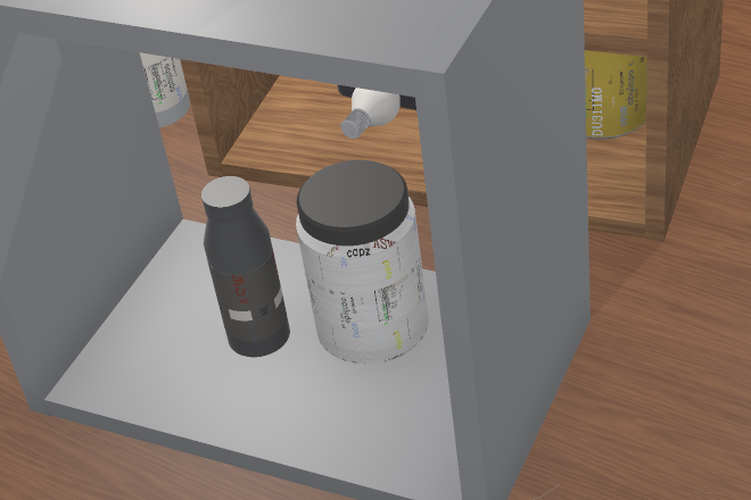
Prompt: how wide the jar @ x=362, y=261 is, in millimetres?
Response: 72 millimeters

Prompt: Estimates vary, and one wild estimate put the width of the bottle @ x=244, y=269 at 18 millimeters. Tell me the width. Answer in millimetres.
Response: 42 millimeters

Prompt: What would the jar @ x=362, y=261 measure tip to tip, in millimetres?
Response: 130 millimeters

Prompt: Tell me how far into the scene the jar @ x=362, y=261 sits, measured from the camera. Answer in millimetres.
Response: 907 millimeters

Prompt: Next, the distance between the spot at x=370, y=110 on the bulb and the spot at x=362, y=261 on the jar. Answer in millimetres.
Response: 260 millimeters

